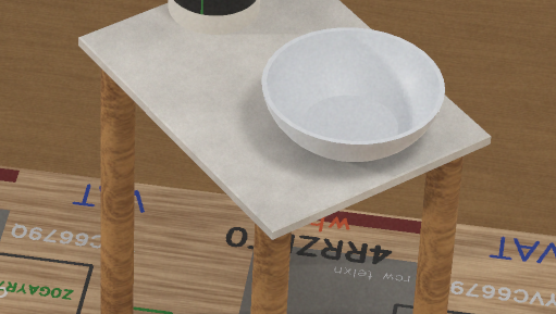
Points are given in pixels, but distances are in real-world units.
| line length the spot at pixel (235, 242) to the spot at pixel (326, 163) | 0.3 m |
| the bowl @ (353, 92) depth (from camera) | 1.8 m |
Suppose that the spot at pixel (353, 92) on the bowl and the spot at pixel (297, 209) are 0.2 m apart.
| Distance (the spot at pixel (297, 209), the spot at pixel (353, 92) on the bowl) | 0.2 m |
